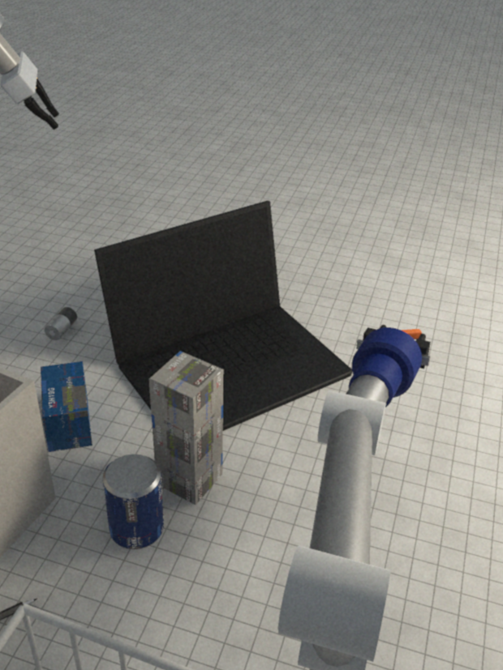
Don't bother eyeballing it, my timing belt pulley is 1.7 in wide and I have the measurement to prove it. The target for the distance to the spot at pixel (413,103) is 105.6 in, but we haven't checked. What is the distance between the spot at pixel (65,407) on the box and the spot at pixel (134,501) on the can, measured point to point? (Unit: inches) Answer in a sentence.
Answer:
It's about 9.2 in.
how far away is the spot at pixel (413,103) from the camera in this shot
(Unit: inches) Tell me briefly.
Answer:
92.1 in from the camera.
